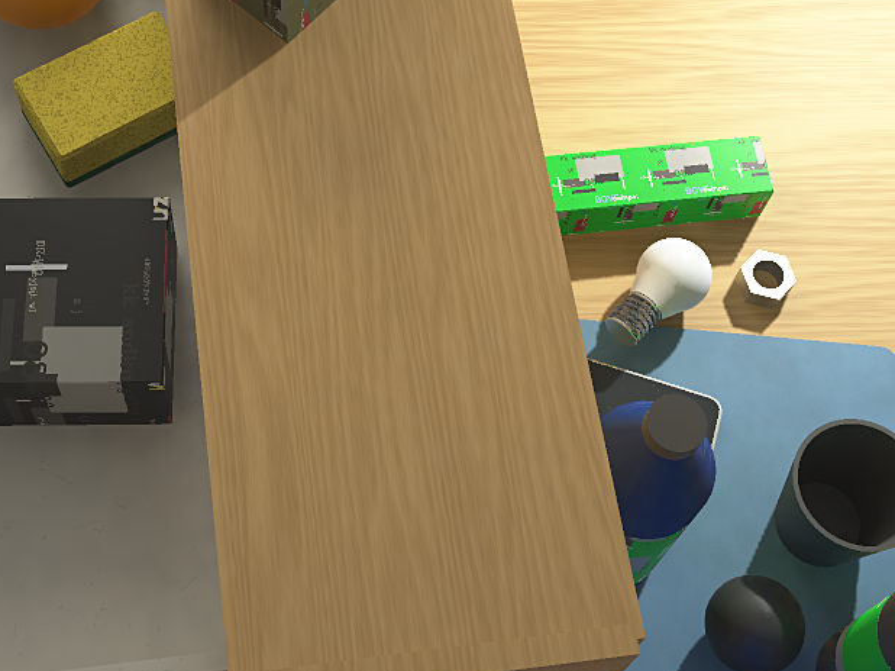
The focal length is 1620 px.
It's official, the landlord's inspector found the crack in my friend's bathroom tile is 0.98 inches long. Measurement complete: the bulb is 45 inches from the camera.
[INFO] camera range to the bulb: 45 inches
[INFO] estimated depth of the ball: 40 inches
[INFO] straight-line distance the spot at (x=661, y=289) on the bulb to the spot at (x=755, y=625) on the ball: 9 inches
